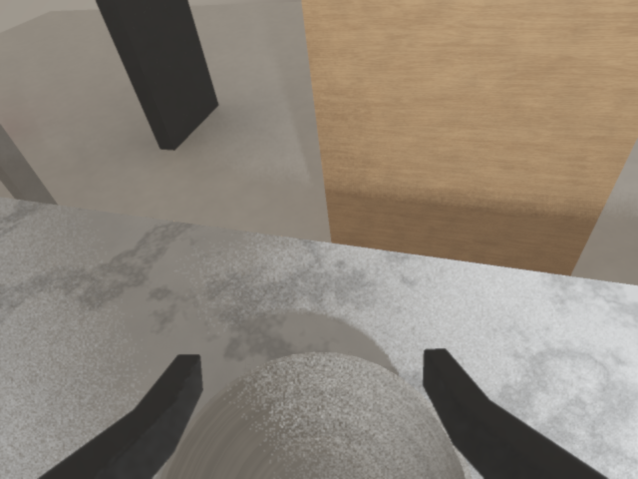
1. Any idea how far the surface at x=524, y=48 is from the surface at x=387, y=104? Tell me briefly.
Around 319 mm.
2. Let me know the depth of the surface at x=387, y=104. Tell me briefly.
I'd say 1033 mm.
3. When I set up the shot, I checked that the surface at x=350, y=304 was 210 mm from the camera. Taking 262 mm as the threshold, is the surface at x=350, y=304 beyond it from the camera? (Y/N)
N.
